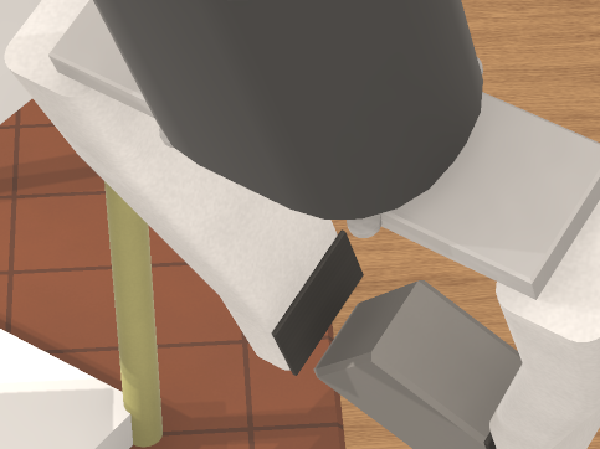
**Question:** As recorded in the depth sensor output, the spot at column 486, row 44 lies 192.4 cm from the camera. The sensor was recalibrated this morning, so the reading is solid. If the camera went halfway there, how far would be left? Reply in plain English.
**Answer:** Going by the figure you gave, it's 96.2 cm.

